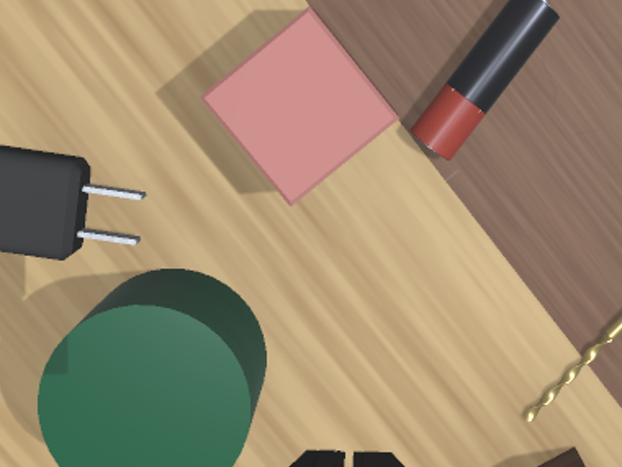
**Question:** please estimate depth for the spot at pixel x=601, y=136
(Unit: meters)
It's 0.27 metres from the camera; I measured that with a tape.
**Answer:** 0.27 metres

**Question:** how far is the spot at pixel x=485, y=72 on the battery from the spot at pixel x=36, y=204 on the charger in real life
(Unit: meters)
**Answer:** 0.103 metres

